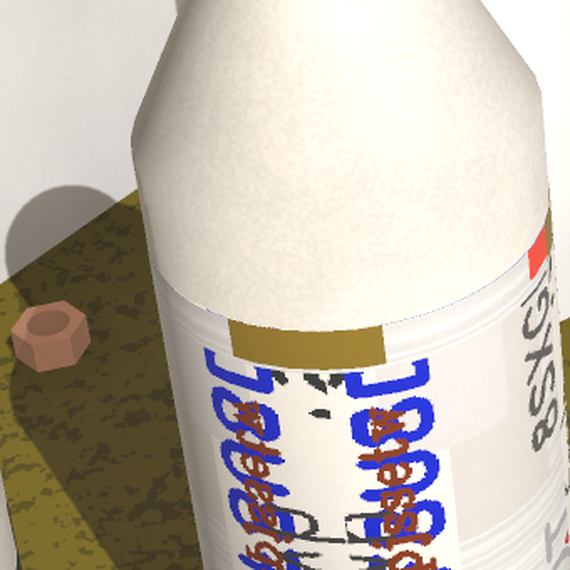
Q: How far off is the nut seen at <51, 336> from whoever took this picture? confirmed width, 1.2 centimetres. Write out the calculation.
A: Actual size = 1.2 cm (given)
Edges: (13, 343), (87, 329)
Size in the image = sqrt((87 - 13)**2 + (343 - 329)**2) = 75 px
Focal length ~ 2370 px
Depth = focal length * actual size / size in the image = 2370 * 1.2 / 75 = 37.9 cm
